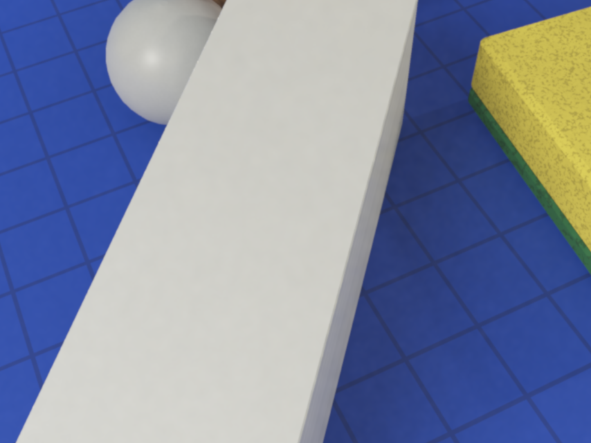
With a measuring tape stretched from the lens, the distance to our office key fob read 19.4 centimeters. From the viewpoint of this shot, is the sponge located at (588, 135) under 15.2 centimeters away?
nope
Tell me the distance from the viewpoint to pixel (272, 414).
about 14.6 centimeters
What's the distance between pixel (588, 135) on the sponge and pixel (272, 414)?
about 12.5 centimeters
